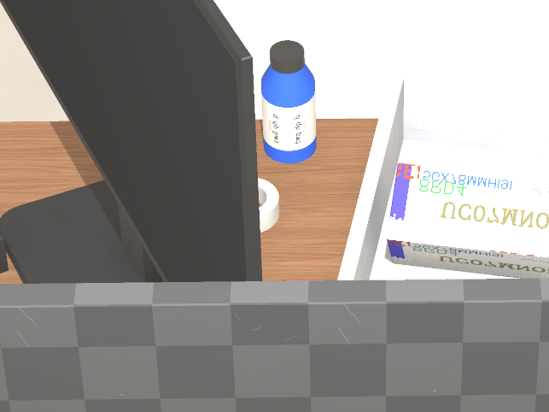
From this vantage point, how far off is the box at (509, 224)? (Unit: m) roughly 2.05 meters
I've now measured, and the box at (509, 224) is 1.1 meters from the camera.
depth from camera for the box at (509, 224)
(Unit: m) 1.1 meters
